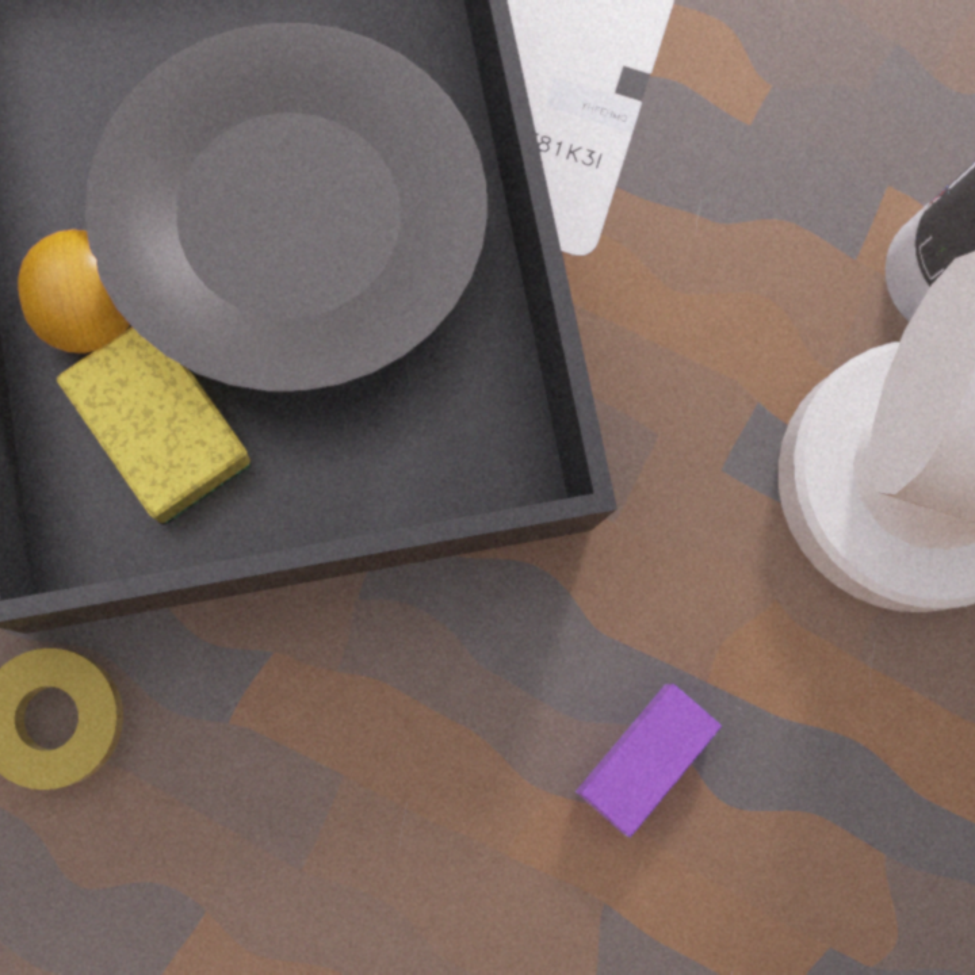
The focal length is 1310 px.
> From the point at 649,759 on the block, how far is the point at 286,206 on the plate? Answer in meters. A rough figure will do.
0.33m
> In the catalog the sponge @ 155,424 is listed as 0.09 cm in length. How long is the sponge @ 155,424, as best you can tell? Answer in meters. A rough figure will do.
About 0.09m, going by the photo. Is 0.09 cm a typo?
